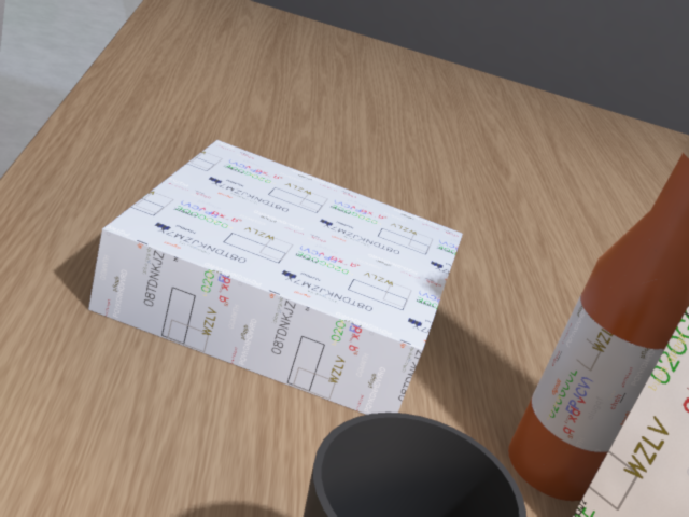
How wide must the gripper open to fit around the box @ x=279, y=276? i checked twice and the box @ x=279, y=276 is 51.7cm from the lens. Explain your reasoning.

Distance from the camera ≈ 51.7 cm (your figure)
Edge pixels: (122, 213), (428, 328)
Span in pixels = √((428 − 122)² + (328 − 213)²) = 327 px
Focal length ≈ 870 px
Real span = distance from the camera × span in pixels ÷ focal length = 51.7 × 327 ÷ 870 = 19.4 cm
